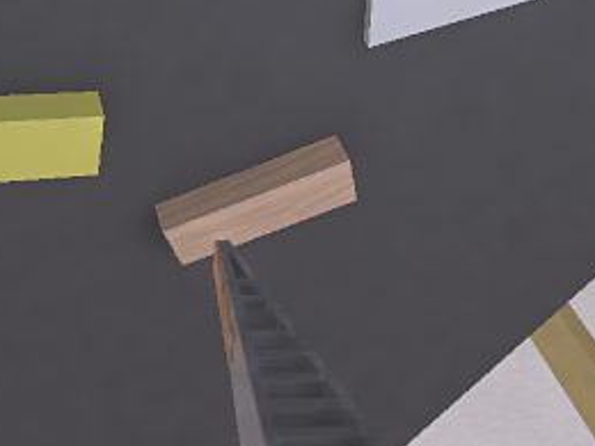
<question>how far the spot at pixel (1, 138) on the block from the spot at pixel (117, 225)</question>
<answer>13.8cm</answer>
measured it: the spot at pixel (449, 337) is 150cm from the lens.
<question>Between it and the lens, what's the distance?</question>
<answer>150cm</answer>
